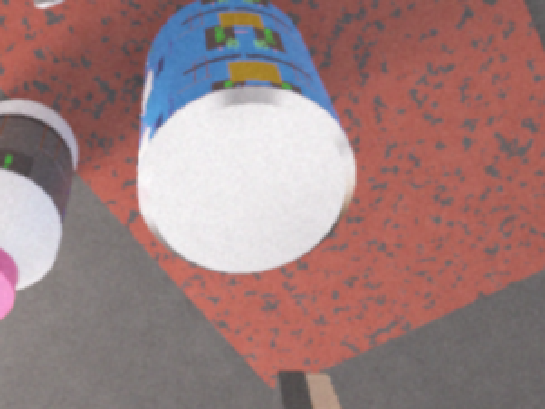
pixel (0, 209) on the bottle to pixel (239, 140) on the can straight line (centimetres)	9.9
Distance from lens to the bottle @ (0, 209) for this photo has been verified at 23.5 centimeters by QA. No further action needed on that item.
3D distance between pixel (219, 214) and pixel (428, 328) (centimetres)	21.9
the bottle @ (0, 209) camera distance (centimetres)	23.5
